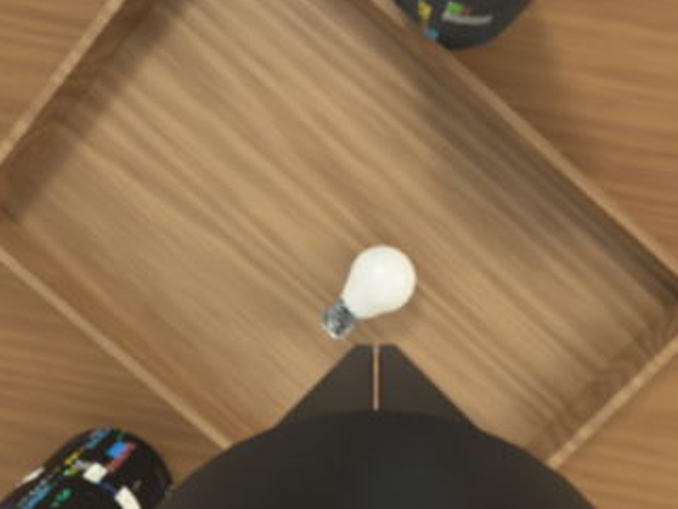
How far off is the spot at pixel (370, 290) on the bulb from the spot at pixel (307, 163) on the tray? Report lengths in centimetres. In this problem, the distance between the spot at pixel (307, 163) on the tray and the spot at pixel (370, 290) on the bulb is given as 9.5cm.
The segment joining the spot at pixel (307, 163) on the tray and the spot at pixel (370, 290) on the bulb has a length of 9.5 cm.
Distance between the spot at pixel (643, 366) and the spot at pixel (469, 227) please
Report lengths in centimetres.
As the crow flies, the spot at pixel (643, 366) to the spot at pixel (469, 227) is 13.5 cm.
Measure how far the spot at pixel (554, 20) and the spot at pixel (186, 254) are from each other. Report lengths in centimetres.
Going straight from the spot at pixel (554, 20) to the spot at pixel (186, 254) covers 28.7 cm.
